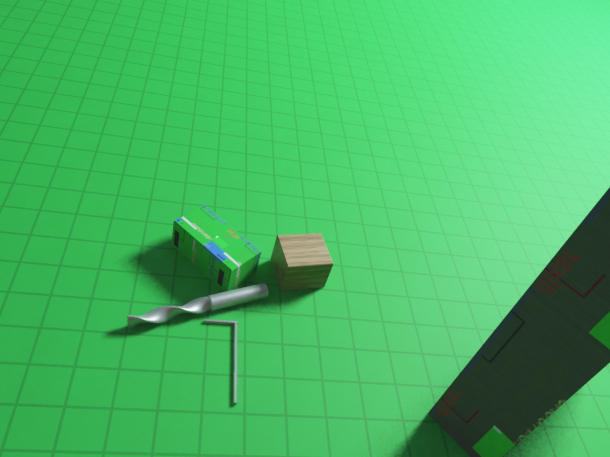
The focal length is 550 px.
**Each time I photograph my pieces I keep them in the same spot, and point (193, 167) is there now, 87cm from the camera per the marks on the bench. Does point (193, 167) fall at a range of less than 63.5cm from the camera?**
No

